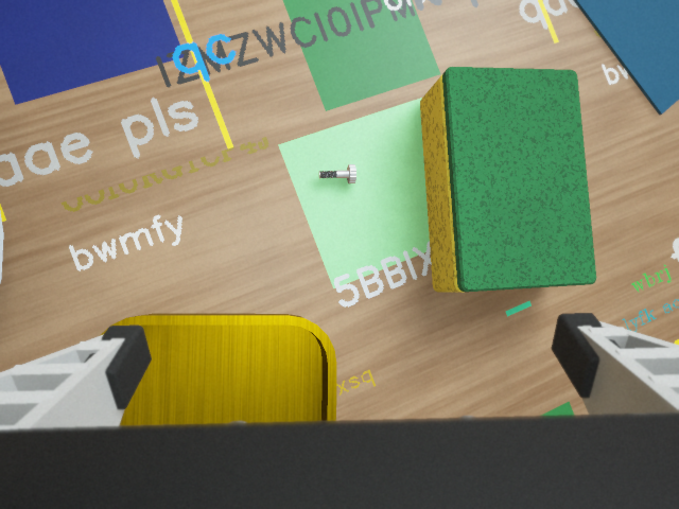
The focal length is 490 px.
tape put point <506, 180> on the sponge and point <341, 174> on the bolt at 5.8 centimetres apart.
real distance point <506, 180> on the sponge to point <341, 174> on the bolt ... 5.8 centimetres.
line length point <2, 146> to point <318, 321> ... 12.4 centimetres.
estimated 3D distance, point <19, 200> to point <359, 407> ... 13.8 centimetres.
